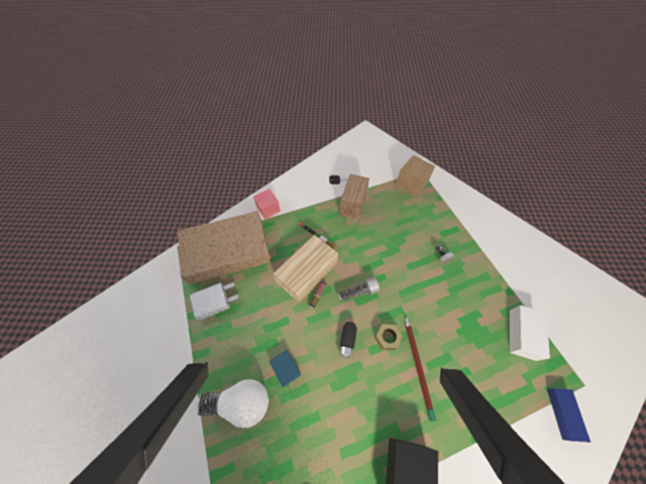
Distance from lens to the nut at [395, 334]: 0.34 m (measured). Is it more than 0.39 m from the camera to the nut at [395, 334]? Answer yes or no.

no

